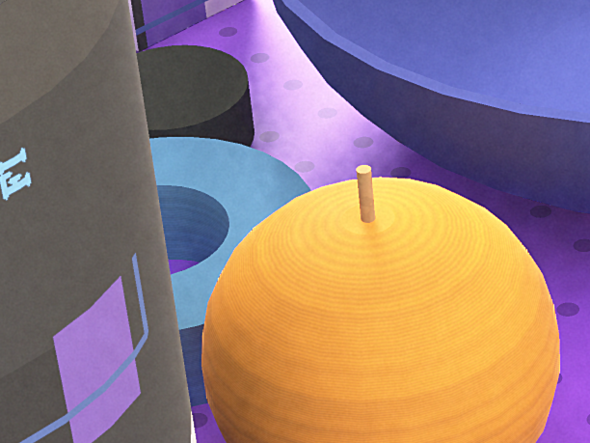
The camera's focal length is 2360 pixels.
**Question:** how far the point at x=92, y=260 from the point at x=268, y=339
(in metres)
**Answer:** 0.093 m

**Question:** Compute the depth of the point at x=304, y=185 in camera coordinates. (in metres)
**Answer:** 0.48 m

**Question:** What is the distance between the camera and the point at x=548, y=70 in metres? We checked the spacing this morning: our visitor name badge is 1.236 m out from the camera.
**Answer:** 0.535 m

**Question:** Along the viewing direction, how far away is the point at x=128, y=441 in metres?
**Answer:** 0.322 m

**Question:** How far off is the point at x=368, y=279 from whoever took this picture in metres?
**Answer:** 0.39 m

